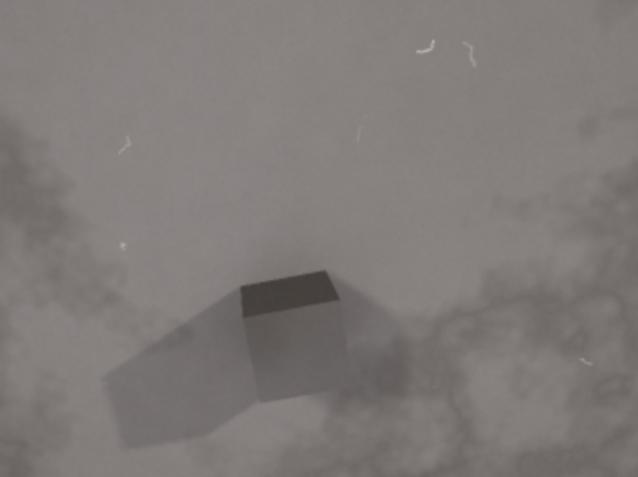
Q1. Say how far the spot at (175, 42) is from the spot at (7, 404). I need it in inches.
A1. around 6 inches

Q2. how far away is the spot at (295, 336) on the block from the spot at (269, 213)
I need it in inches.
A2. around 1.9 inches

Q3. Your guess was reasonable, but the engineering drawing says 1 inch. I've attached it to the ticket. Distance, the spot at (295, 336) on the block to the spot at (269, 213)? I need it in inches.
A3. 1 inch

